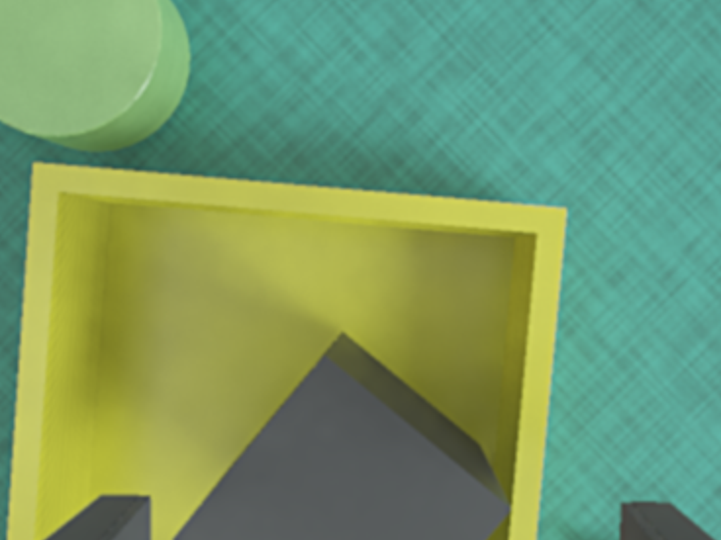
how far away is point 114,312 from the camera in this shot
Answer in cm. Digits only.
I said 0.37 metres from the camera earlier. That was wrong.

22.1

